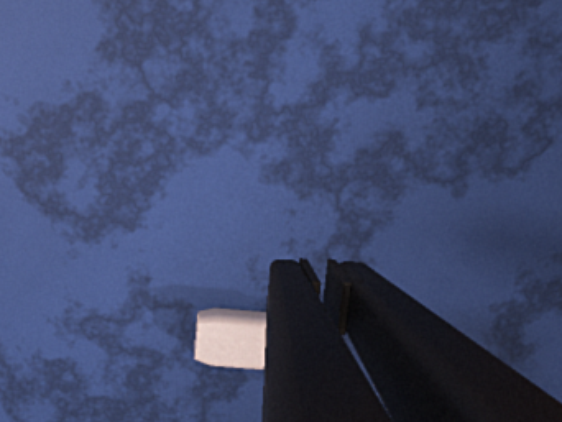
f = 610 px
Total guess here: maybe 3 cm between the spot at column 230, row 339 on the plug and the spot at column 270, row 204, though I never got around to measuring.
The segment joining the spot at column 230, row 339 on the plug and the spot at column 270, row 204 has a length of 5 cm.
